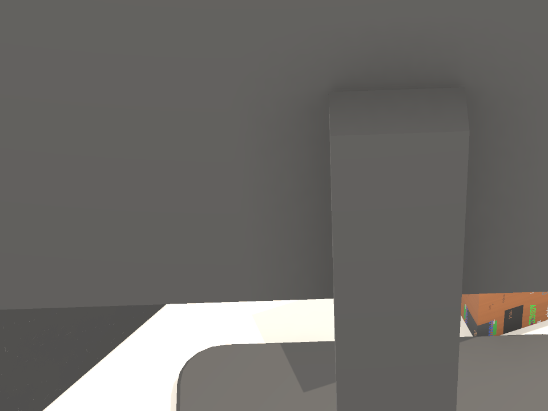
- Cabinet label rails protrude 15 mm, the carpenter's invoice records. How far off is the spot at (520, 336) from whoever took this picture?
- Roughly 1069 mm.
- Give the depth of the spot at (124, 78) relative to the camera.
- Roughly 808 mm.
